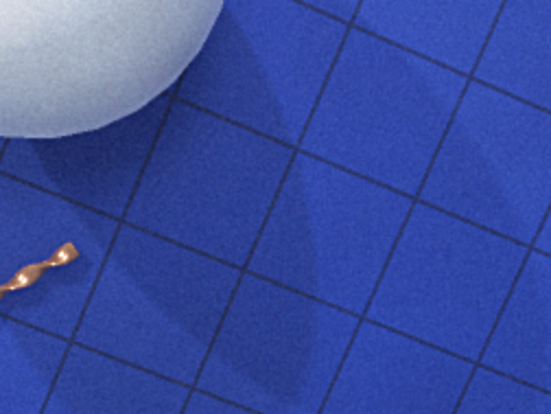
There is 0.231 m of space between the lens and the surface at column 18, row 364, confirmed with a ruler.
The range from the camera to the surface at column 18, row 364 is 0.231 m.
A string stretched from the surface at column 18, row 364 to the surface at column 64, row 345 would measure 0.01 m.
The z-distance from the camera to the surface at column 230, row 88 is 0.227 m.
